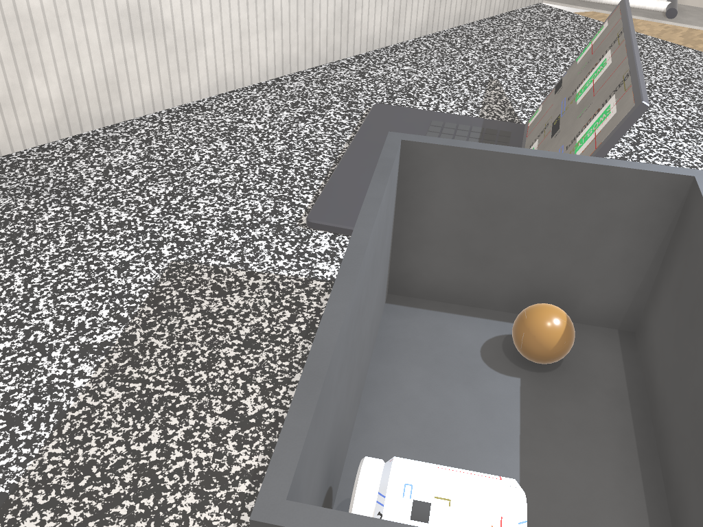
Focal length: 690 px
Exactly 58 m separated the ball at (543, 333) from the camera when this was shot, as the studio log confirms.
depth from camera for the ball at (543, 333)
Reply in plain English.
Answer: That 58 m doesn't fit this picture. I'd estimate 57.8 cm.
